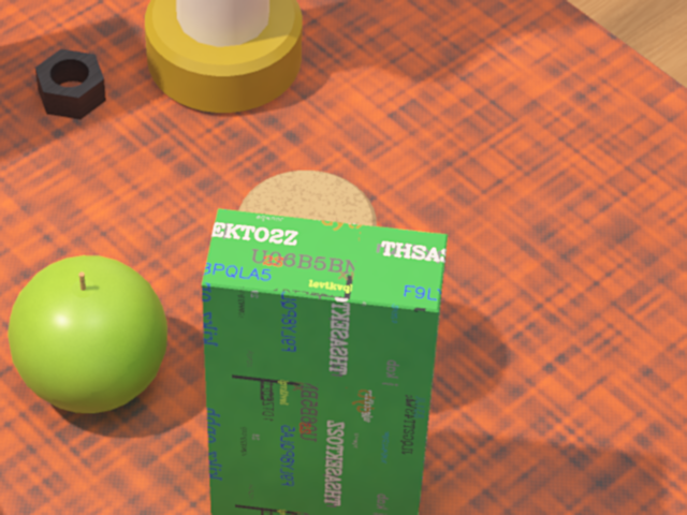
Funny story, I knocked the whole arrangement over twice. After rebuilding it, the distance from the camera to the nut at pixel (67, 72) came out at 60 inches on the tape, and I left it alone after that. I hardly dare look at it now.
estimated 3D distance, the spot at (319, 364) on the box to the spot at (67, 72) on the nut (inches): 17.8
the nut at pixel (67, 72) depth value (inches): 60
